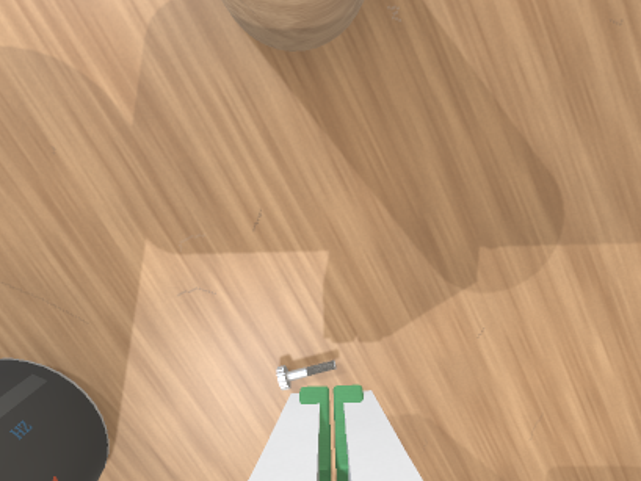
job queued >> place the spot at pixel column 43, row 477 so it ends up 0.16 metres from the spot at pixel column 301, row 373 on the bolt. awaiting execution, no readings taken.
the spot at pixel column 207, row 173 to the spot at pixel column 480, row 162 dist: 0.07 metres
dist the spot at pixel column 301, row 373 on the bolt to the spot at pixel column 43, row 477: 0.07 metres
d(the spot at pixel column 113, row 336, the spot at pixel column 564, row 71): 0.15 metres
